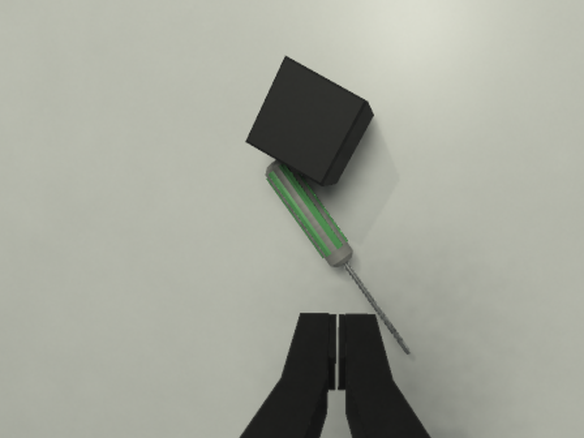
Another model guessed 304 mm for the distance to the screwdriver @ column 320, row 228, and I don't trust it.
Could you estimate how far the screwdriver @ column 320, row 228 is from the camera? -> 230 mm.
